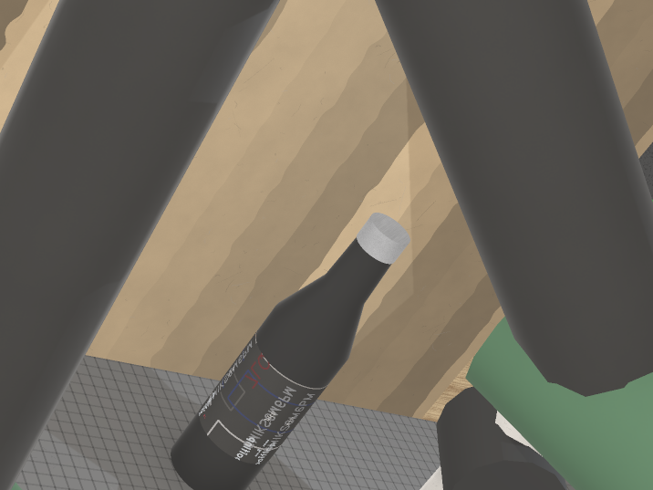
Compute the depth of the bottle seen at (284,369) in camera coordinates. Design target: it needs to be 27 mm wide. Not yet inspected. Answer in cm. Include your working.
Actual size ≈ 5.8 cm
Endpoints: (259, 328), (329, 382)
Size in the image = √((329 − 259)² + (382 − 328)²) = 88 px
Focal length ≈ 1530 px
Depth = focal length × actual size ÷ size in the image = 1530 × 5.8 ÷ 88 = 100.8 cm
